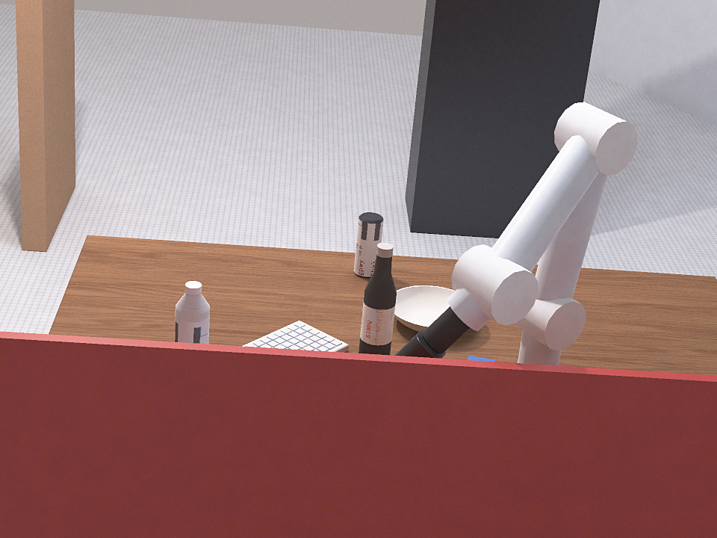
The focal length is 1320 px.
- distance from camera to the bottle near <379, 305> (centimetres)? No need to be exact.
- 243cm
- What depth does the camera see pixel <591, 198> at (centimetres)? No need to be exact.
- 221cm
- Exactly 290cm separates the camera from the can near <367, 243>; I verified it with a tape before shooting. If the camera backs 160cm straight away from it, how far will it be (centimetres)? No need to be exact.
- 450cm
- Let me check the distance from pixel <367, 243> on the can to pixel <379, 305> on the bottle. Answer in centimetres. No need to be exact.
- 38cm
